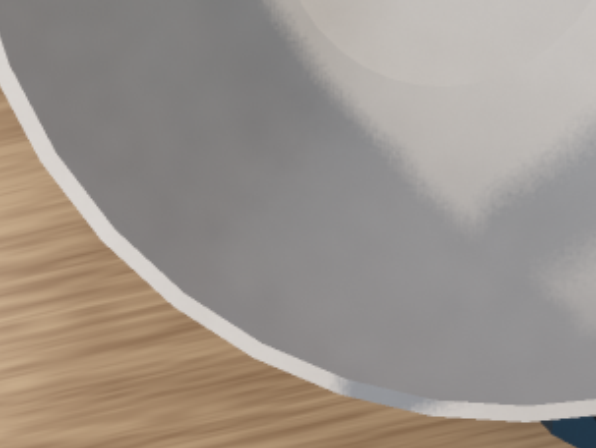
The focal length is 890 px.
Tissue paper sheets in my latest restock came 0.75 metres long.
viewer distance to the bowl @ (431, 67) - 0.21 metres
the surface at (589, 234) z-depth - 0.2 metres
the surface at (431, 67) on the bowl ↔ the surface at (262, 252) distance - 0.06 metres
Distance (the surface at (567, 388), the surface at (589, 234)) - 0.05 metres
